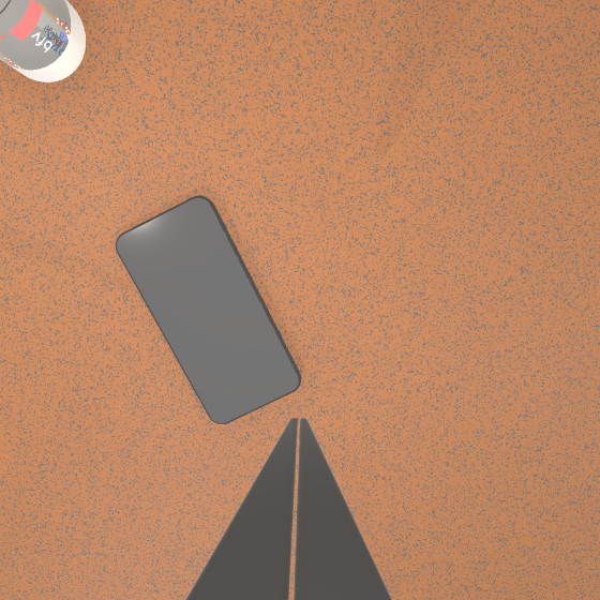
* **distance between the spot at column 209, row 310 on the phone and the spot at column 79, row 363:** 10.8 cm
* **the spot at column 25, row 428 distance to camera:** 25.4 cm
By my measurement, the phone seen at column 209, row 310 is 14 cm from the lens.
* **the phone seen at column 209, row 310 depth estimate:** 14 cm
